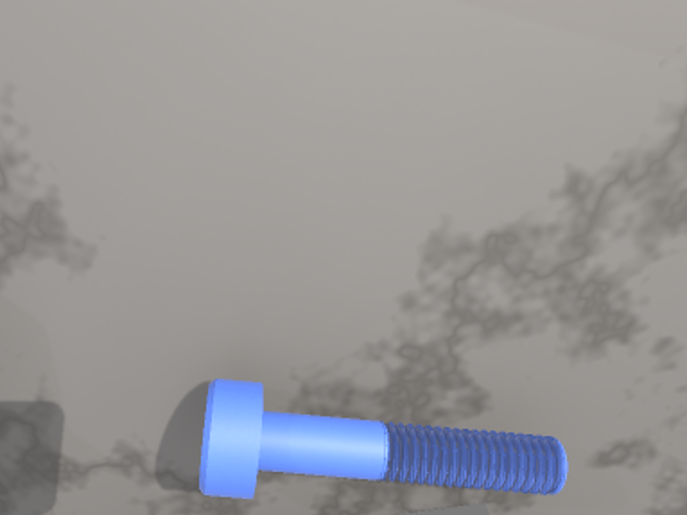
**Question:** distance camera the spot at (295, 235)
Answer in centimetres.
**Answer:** 15.5 cm.

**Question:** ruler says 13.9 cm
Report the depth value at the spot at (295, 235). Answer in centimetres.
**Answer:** 13.9 cm.

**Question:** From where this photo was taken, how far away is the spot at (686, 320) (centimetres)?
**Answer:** 16 cm.

